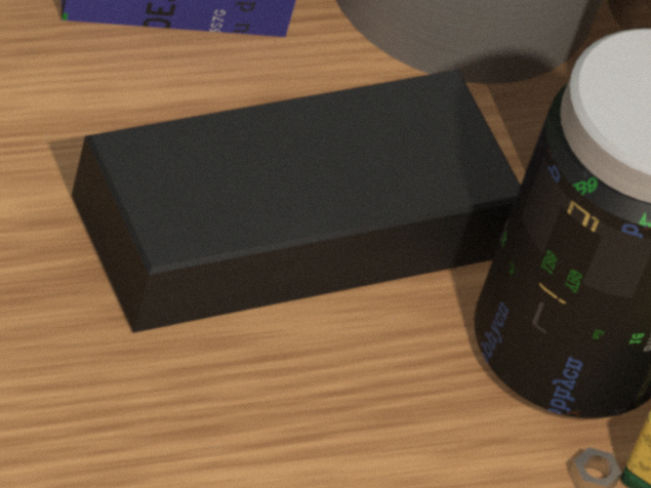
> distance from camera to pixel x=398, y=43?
118.2 cm
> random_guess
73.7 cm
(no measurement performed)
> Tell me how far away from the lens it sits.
118.2 cm
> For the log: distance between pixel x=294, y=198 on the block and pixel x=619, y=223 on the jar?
11.4 cm
